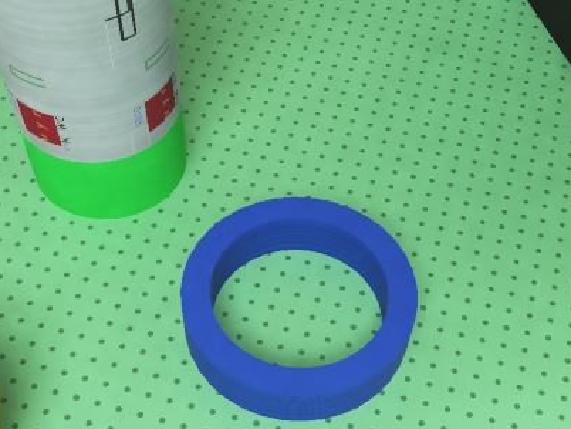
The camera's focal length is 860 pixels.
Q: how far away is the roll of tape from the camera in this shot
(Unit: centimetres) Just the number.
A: 39.4
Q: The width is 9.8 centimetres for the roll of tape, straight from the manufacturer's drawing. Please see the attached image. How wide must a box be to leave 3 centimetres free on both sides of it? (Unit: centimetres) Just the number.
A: 15.8
